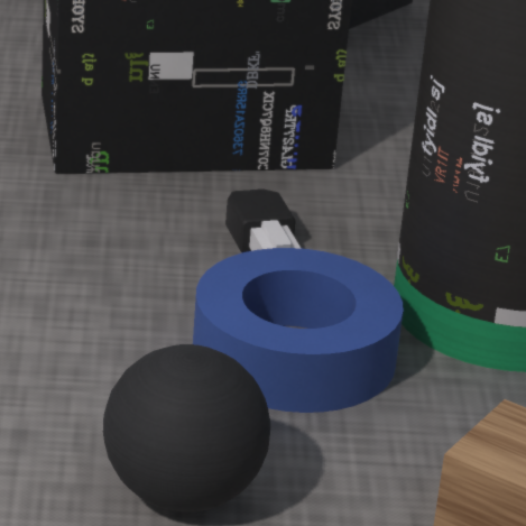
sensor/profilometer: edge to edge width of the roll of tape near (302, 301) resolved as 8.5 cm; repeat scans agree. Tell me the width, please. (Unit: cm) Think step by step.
Actual span ~ 8.5 cm, as given
No estimate is needed, so the answer is 8.5 cm.
